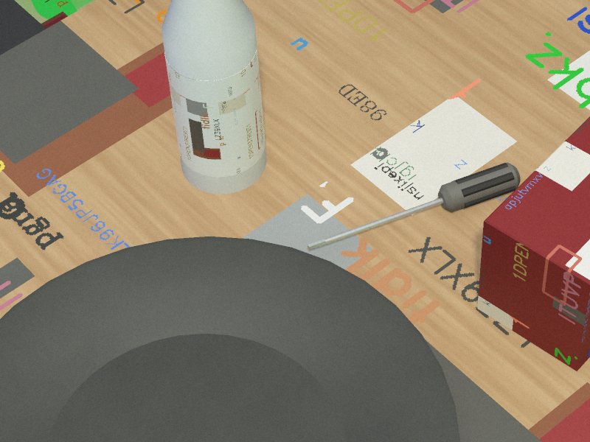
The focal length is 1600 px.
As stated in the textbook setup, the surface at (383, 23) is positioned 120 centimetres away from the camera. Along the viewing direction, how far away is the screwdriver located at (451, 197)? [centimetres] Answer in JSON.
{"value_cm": 106.2}
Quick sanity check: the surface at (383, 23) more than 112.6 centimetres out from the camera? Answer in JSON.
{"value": true}
